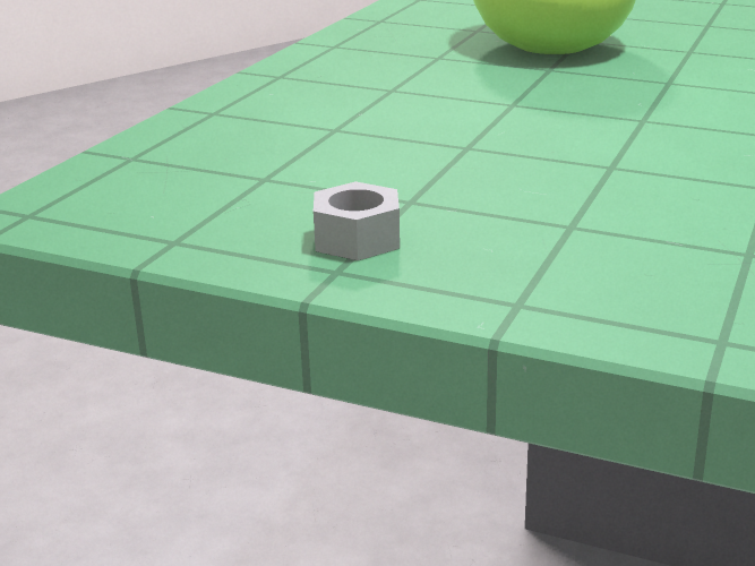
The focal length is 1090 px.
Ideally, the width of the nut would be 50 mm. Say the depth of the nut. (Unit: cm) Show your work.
Physical size ≈ 2.5 cm
Edges: (314, 220), (399, 220)
Size in the image = 399 - 314 = 85 px
Distance = focal length · physical size / size in the image = 1090 · 2.5 / 85 = 32.1 cm
